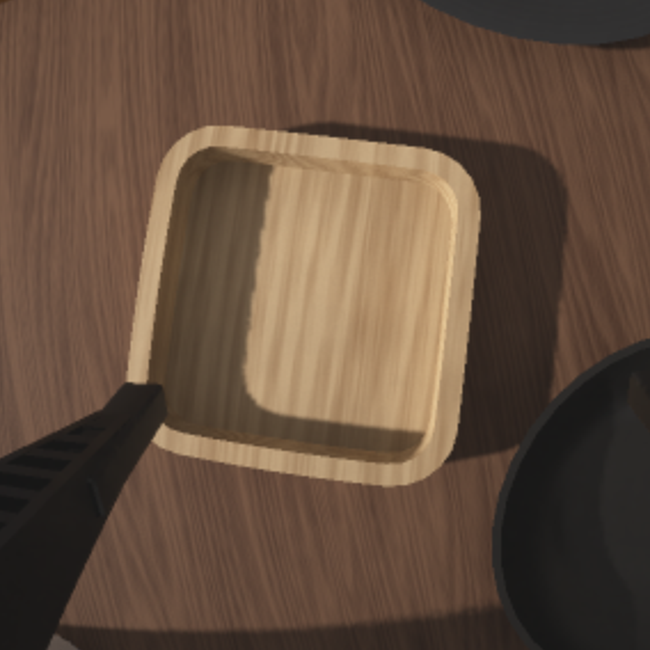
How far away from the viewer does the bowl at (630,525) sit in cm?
22
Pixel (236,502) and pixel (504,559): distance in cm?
9.9
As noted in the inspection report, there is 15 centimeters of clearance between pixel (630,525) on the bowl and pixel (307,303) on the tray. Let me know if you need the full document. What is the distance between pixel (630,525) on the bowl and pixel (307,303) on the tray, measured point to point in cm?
15
